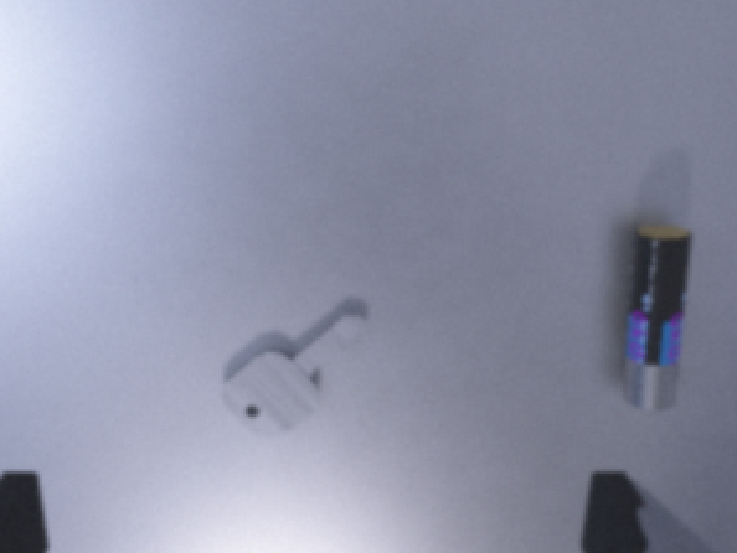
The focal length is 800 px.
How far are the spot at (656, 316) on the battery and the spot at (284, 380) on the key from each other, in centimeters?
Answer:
Roughly 10.4 centimetres
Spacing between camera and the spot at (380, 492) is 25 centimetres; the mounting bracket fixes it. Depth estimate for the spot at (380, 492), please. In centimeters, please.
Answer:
25 centimetres
